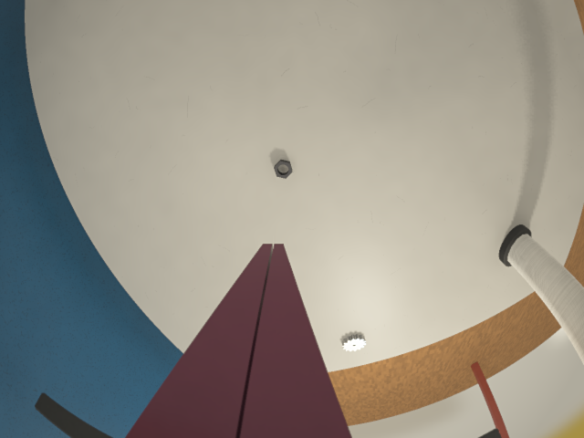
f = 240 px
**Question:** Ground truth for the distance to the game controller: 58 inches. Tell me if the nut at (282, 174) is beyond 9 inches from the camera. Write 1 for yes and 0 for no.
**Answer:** 1

